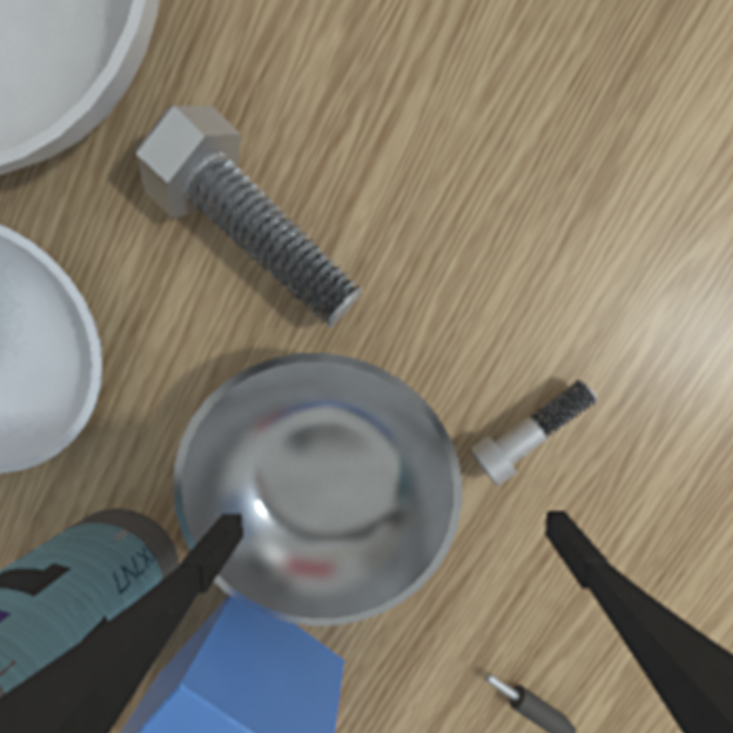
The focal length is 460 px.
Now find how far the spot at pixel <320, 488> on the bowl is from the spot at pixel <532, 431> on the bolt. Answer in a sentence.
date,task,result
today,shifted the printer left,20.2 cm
The straight-line distance between the spot at pixel <532, 431> on the bolt and the spot at pixel <320, 488> on the bowl is 8.8 cm.
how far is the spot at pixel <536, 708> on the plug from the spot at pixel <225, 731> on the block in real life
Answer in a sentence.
Measured point to point, the spot at pixel <225, 731> on the block and the spot at pixel <536, 708> on the plug are 13.5 cm apart.
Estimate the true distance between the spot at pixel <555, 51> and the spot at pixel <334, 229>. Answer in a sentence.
Going straight from the spot at pixel <555, 51> to the spot at pixel <334, 229> covers 10 cm.
